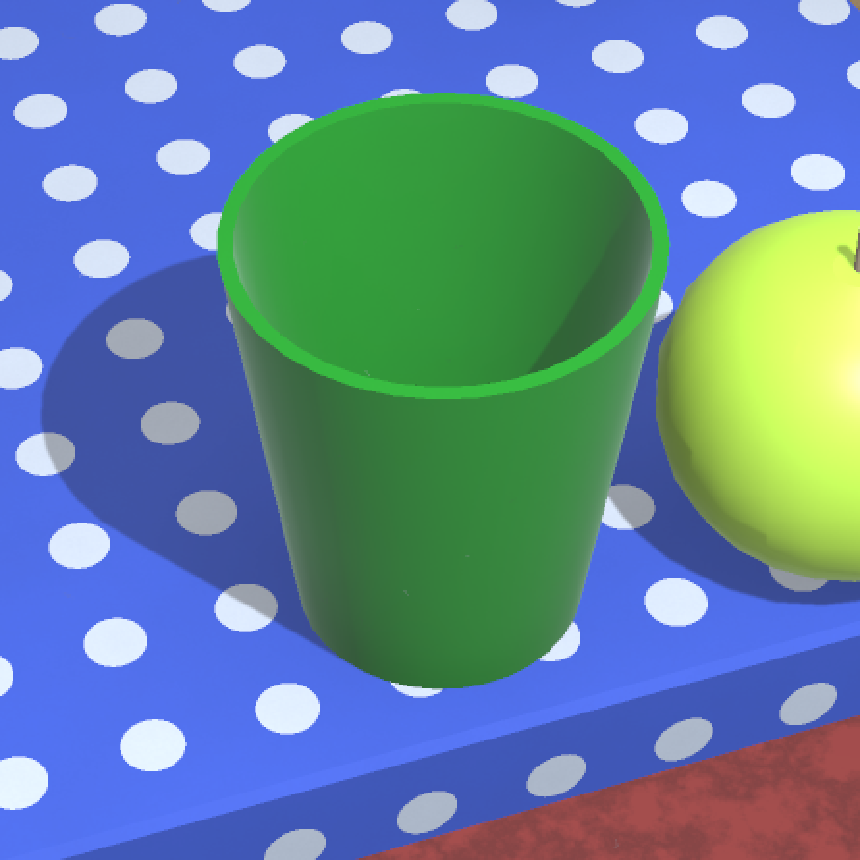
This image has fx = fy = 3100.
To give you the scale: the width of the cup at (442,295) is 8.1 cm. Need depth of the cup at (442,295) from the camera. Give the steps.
Actual span = 8.1 cm (from the question)
Edges: (236, 334), (622, 435)
Span in pixels = sqrt((622 - 236)^2 + (435 - 334)^2) = 399 px
Depth = focal length * actual span / span in pixels = 3100 * 8.1 / 399 = 62.9 cm
